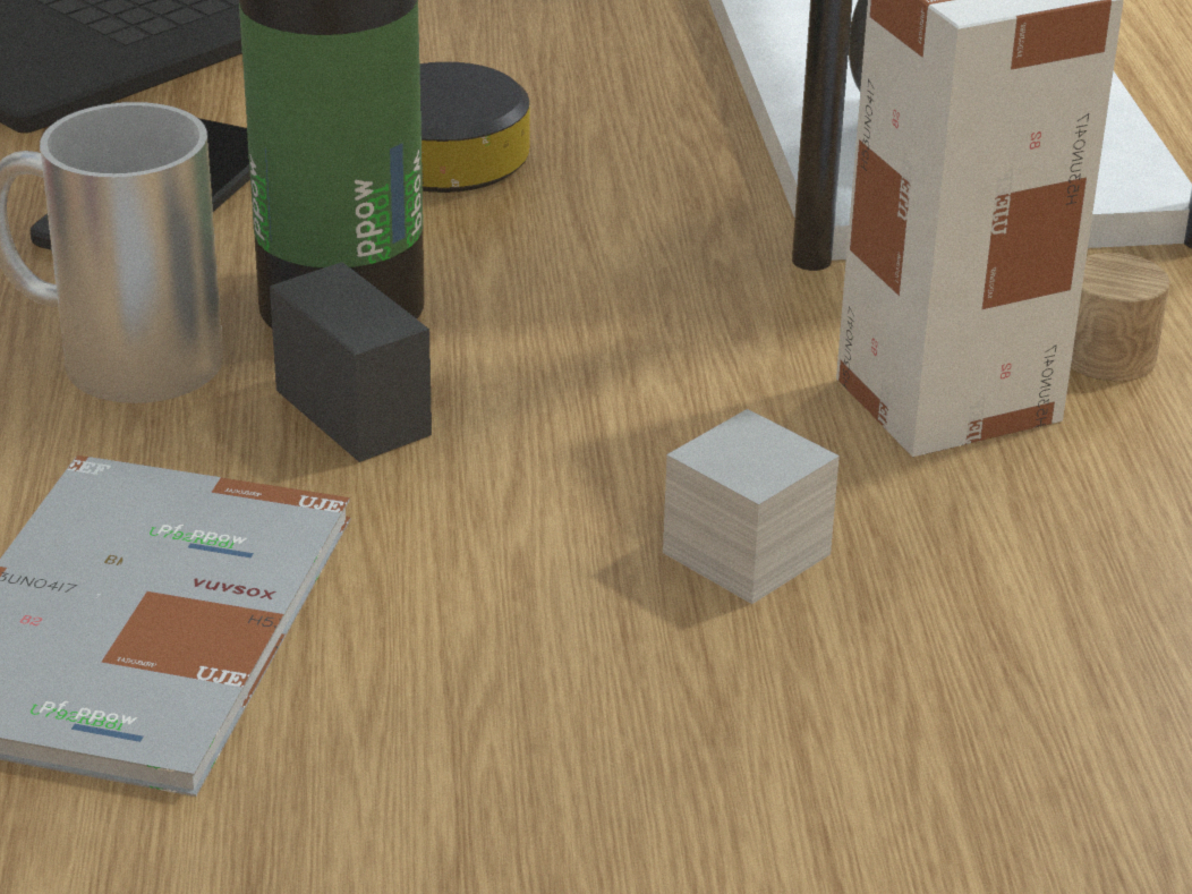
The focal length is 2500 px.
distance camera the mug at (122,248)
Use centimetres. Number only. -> 103.3
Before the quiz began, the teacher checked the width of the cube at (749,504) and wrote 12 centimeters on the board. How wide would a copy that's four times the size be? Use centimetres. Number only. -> 48
